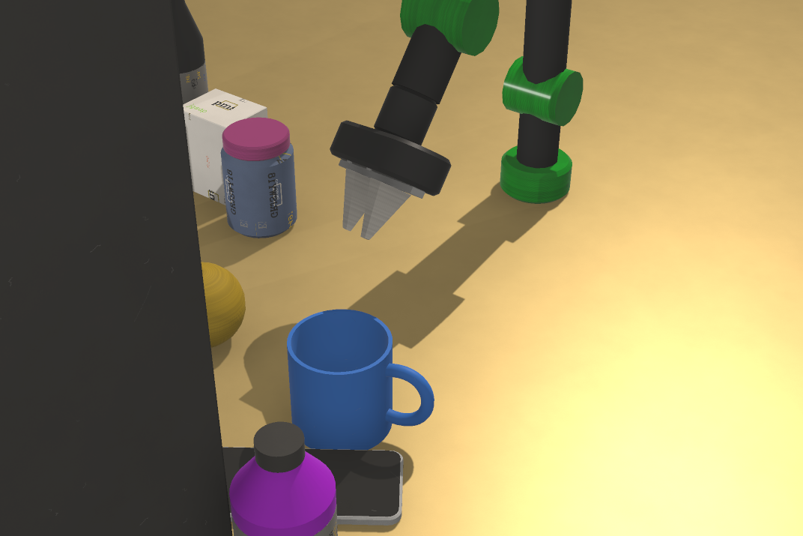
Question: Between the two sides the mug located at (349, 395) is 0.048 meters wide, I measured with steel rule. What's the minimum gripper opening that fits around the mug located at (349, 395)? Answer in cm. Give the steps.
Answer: True size = 4.8 cm (given)
No estimate is needed, so the answer is 4.8 cm.
